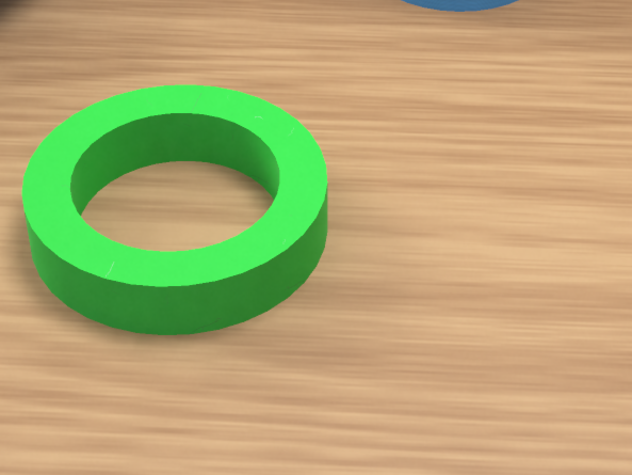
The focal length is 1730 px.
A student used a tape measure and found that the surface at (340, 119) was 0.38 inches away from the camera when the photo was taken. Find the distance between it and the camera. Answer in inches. Roughly 27.2 inches. The 0.38 inches figure must have the wrong number or unit.
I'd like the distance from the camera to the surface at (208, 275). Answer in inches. roughly 23.3 inches
